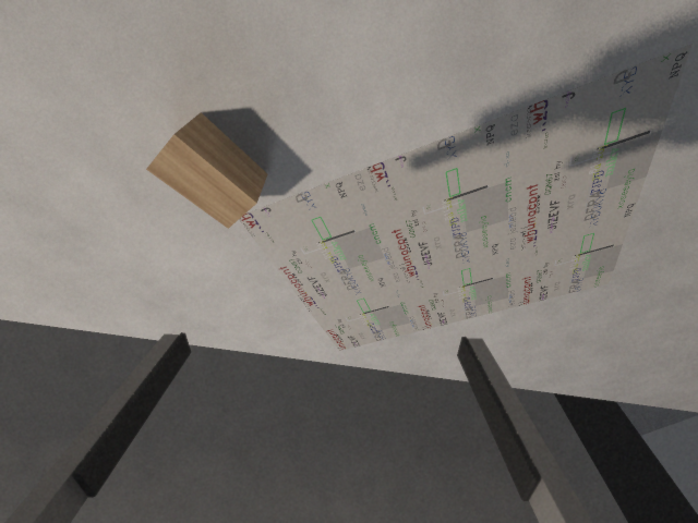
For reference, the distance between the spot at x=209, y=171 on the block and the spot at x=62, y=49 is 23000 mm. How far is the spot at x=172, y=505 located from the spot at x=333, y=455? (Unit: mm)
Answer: About 271 mm
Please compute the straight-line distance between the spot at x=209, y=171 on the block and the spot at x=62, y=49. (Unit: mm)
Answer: 23000 mm can't be right. It looks like about 96 mm.
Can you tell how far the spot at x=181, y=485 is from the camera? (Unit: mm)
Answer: About 463 mm
